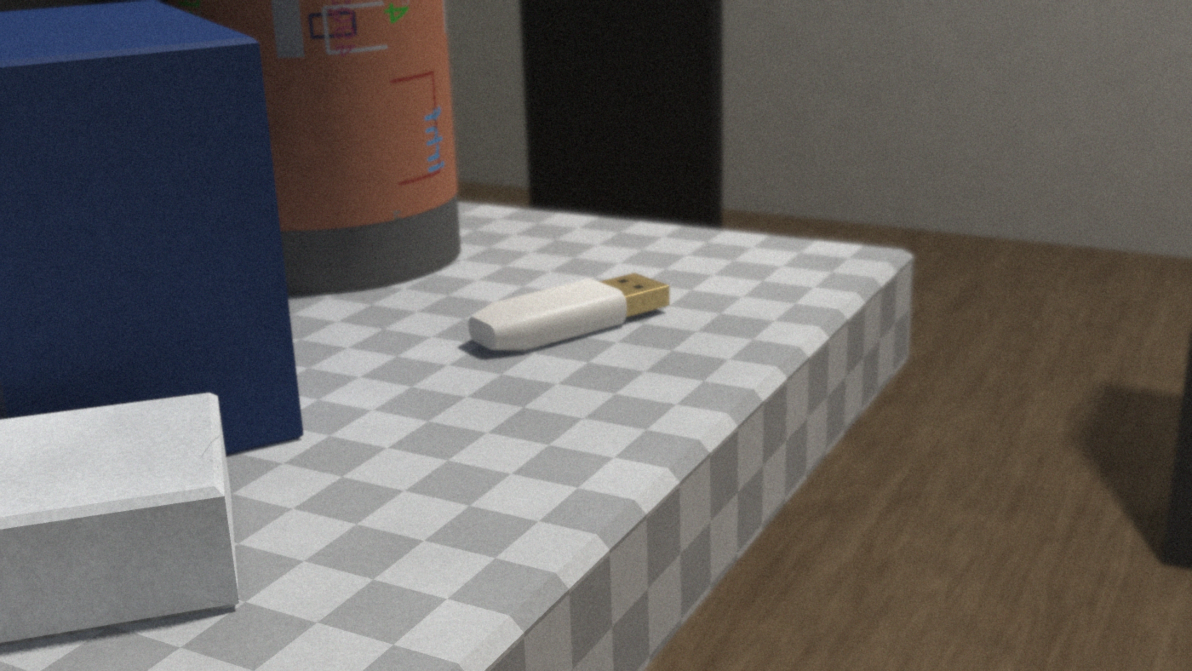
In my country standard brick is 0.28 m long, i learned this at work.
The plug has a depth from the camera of 0.266 m.
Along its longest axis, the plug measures 0.043 m.
